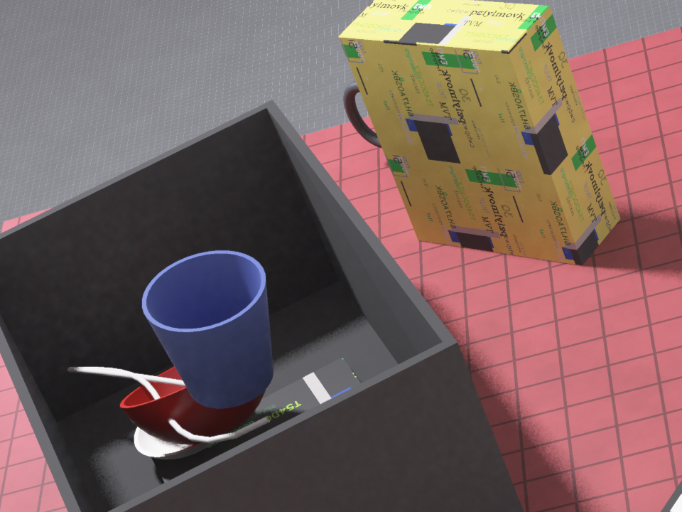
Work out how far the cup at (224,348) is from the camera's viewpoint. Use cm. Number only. 157
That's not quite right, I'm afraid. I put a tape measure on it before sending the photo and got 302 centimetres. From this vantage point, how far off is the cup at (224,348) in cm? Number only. 302
